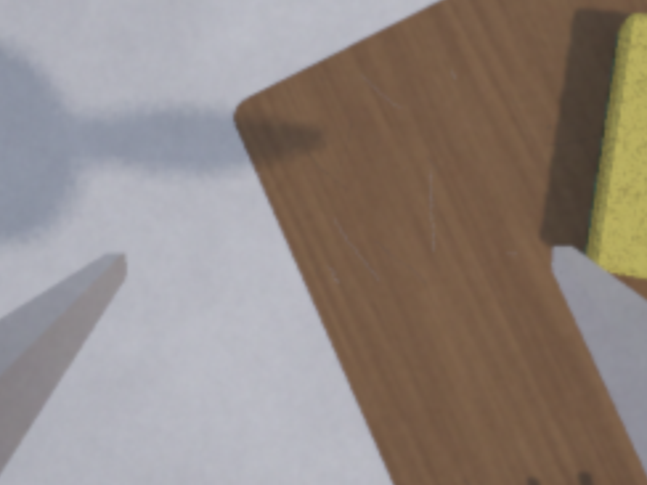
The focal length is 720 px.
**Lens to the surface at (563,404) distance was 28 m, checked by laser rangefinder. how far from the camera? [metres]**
That 28 m doesn't fit this picture. I'd estimate 0.273 m.

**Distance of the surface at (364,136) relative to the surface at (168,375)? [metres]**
They're about 0.127 m apart.

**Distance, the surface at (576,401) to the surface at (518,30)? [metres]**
Looks like 0.144 m.

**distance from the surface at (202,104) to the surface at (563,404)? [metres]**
It comes to 0.187 m.

